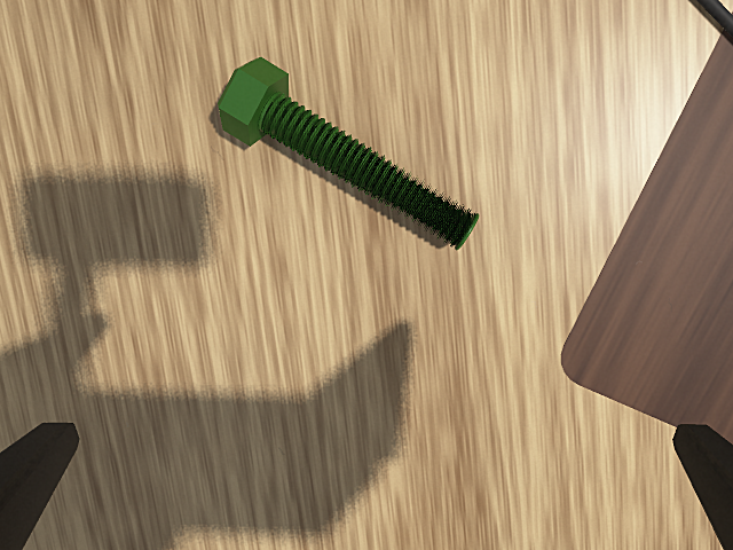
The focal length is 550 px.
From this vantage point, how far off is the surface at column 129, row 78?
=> The camera is 21.6 centimetres from the surface at column 129, row 78.
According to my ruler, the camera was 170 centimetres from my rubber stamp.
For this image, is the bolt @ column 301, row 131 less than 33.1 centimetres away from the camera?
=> yes
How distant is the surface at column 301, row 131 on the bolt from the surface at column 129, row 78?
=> 7.4 centimetres or so.
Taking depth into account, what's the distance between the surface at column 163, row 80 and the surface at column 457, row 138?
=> Roughly 11.2 centimetres.
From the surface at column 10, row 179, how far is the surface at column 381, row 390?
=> approx 16.7 centimetres
